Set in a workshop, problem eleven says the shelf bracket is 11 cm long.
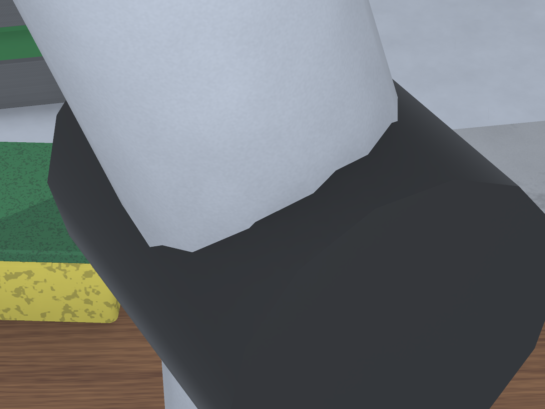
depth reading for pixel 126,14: 26 cm
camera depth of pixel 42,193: 59 cm
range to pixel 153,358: 57 cm
